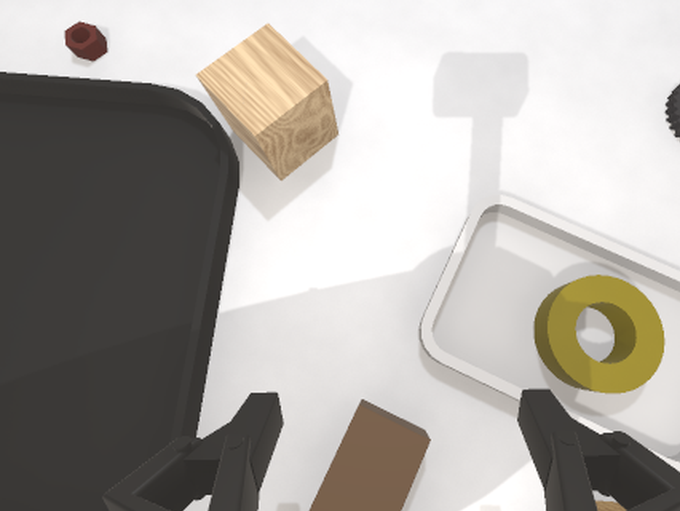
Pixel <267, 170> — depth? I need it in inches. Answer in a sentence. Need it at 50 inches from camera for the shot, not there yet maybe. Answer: I'd say 9.7 inches.
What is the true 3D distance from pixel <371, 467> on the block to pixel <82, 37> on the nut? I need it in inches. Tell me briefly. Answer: roughly 12.7 inches
